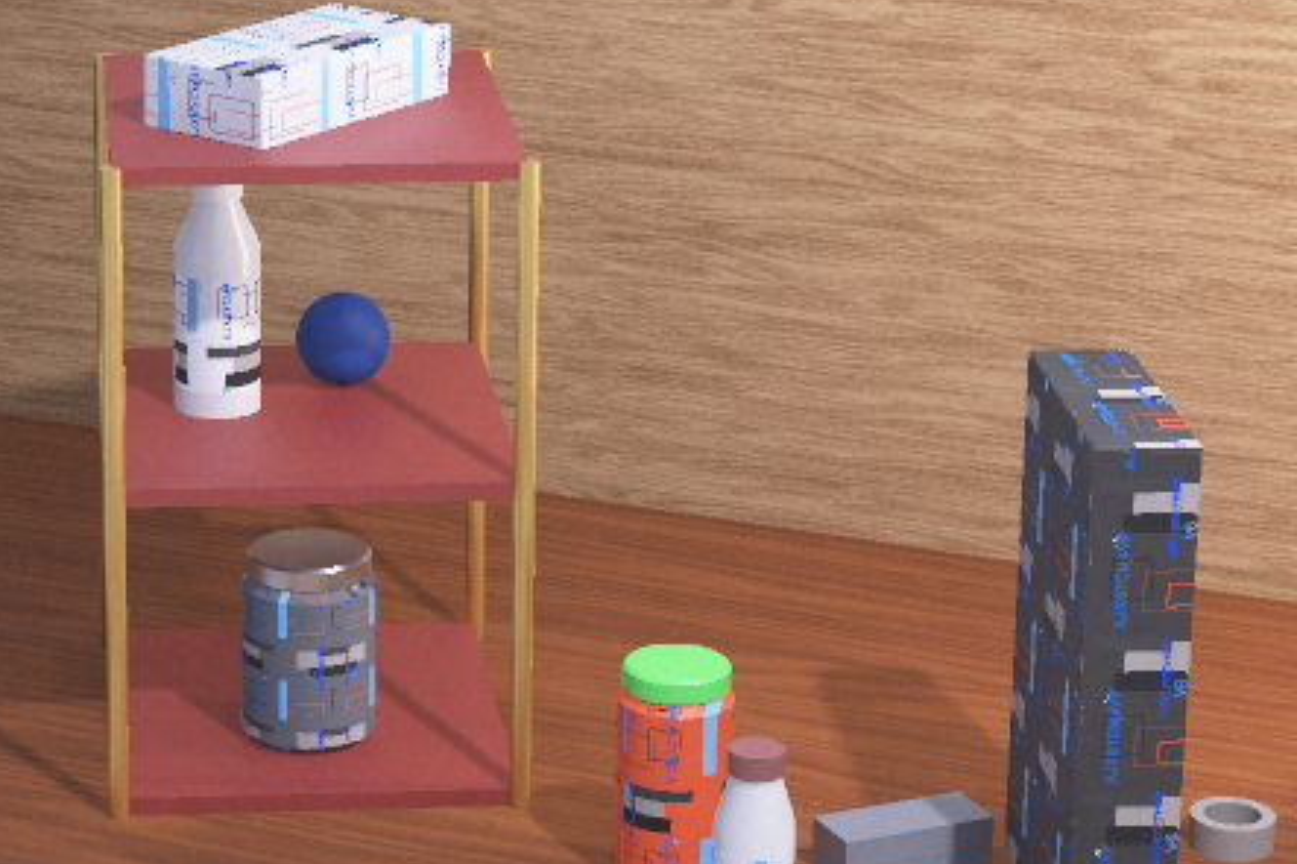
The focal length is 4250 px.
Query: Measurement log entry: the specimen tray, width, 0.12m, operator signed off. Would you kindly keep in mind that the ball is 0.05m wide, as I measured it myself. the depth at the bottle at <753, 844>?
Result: 1.95m
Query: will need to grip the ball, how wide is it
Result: 0.05m
